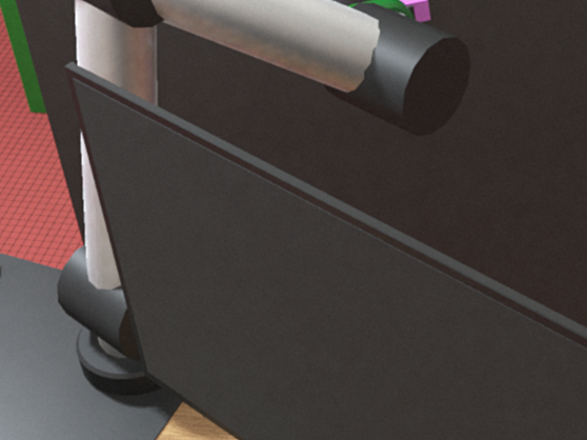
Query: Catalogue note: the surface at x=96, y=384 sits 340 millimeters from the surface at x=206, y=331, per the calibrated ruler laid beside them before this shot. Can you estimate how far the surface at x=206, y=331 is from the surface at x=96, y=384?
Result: The stated value is 340 millimeters.
